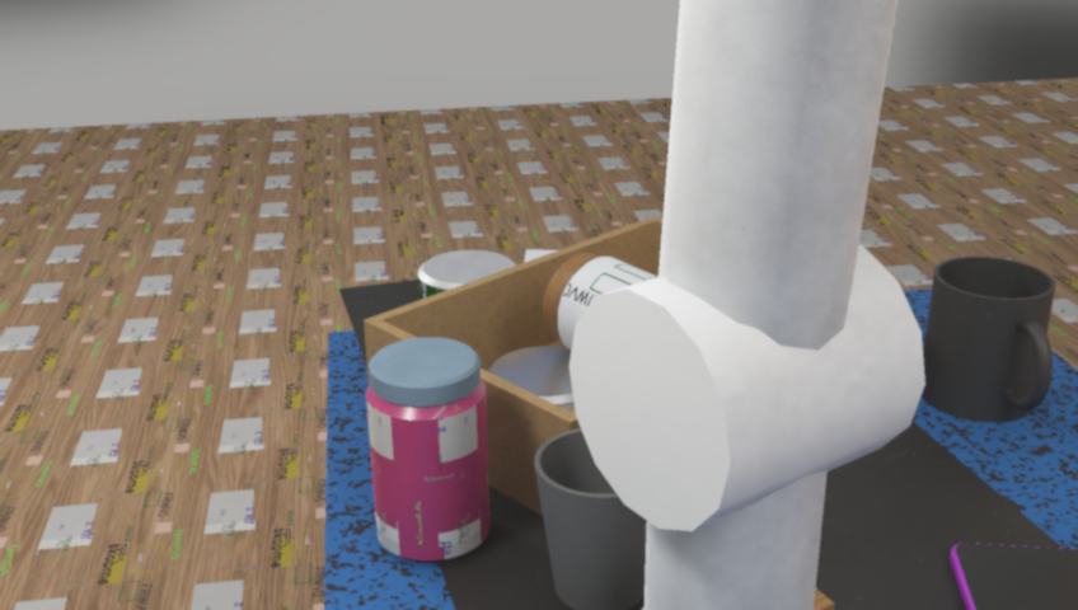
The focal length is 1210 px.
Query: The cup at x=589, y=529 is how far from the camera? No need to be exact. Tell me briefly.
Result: Looks like 0.62m.
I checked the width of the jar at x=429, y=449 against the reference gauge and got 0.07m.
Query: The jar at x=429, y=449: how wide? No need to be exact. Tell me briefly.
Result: The answer is 0.07m.
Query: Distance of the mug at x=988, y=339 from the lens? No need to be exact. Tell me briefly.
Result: That's 0.88m.
